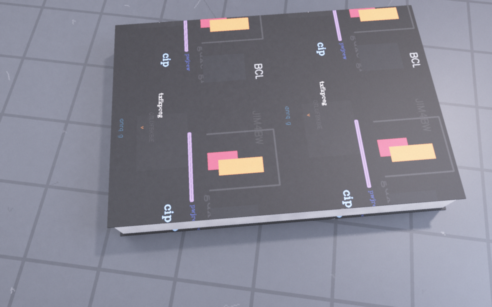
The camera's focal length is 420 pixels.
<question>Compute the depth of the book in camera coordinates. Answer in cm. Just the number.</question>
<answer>27.9</answer>
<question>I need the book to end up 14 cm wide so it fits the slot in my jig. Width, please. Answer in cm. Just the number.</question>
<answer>15.2</answer>
